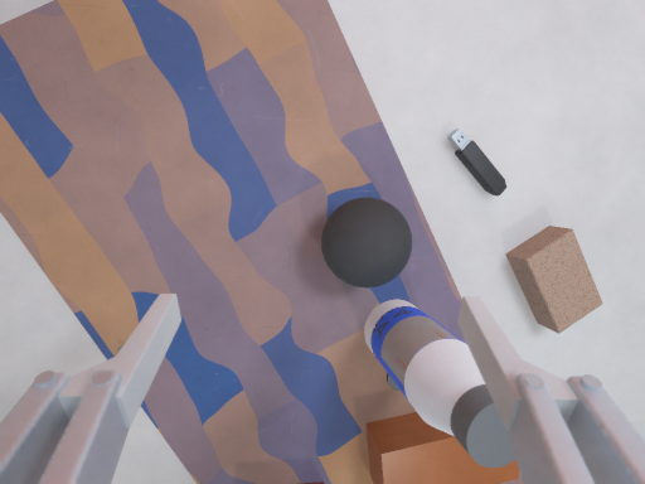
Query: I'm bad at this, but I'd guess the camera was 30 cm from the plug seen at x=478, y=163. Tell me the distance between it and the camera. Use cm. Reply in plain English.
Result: The depth of the plug seen at x=478, y=163 is 25.8 centimeters.
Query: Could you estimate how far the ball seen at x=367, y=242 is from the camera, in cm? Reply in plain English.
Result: In camera coordinates, the ball seen at x=367, y=242 has a depth of 20.6 centimeters.
